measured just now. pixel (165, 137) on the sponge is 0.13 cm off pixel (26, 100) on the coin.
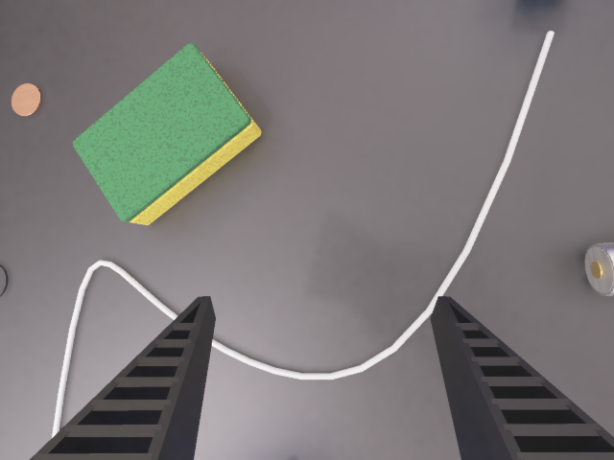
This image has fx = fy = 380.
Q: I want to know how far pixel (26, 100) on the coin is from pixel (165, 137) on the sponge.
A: It looks closer to 0.13 m, so I'd double-check that 0.13 cm.
